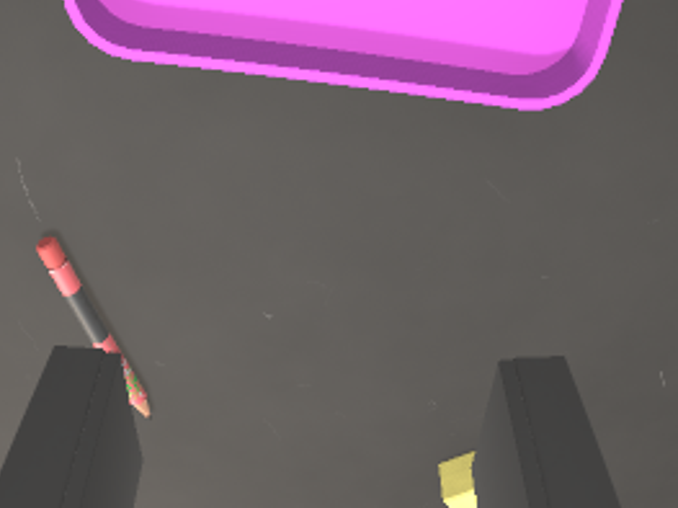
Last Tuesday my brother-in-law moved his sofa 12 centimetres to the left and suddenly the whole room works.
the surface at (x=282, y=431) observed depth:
39.9 centimetres
